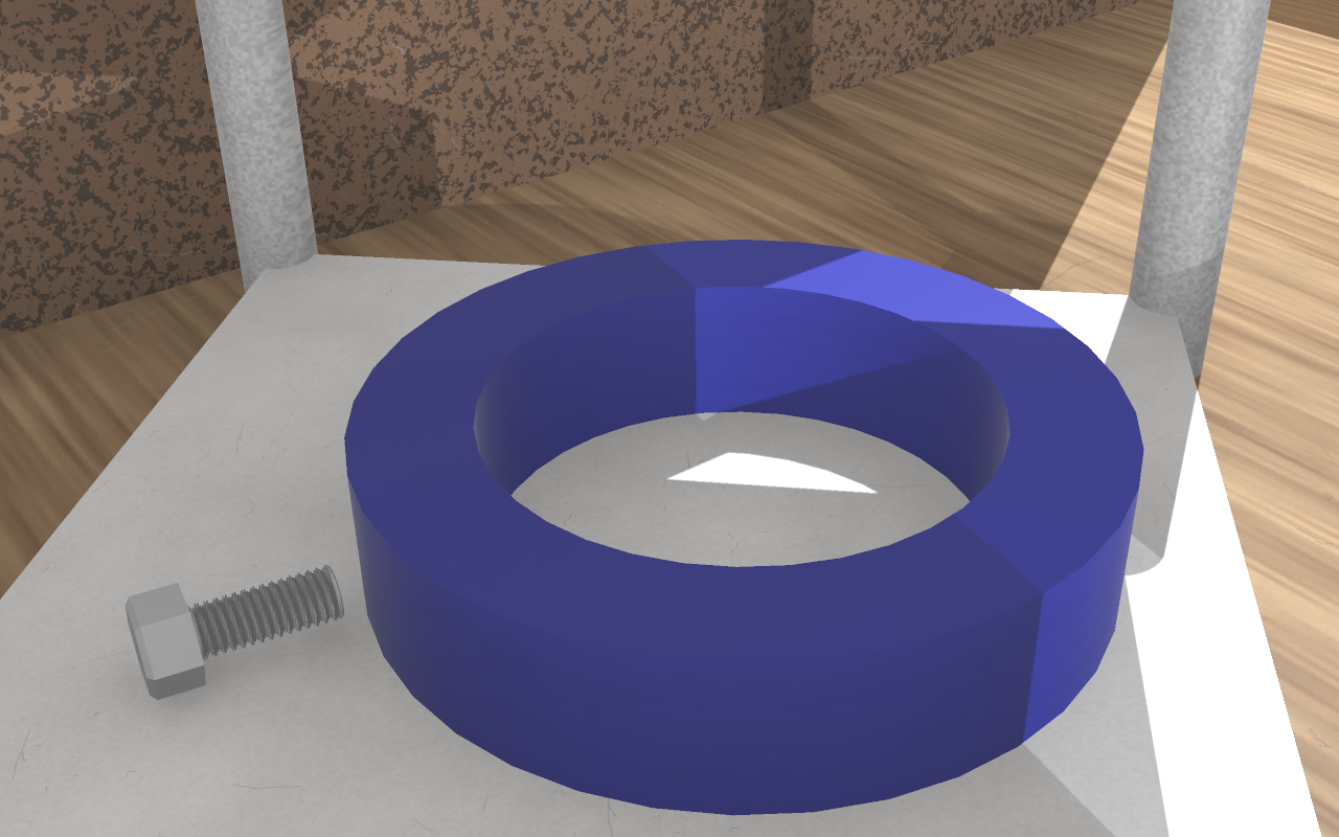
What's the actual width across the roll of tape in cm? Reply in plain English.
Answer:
10.1 cm or so.
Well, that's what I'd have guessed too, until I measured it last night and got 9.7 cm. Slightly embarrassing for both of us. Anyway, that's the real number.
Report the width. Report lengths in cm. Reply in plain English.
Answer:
9.7 cm wide.
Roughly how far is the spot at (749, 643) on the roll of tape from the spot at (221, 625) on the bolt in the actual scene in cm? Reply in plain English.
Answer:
Straight line: 7.3 cm.
